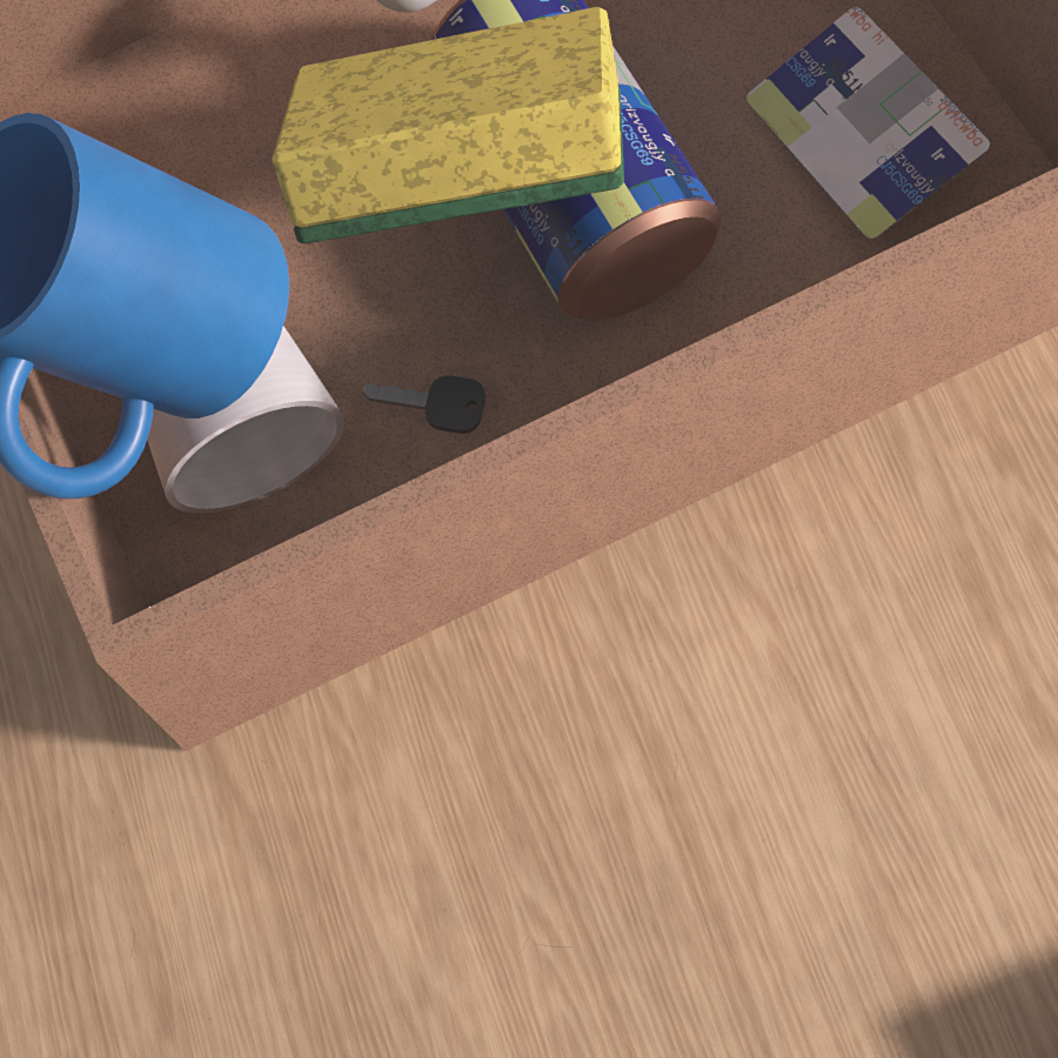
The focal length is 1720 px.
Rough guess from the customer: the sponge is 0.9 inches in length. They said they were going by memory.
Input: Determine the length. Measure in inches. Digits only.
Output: 4.5
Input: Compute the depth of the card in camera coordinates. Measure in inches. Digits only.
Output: 25.8
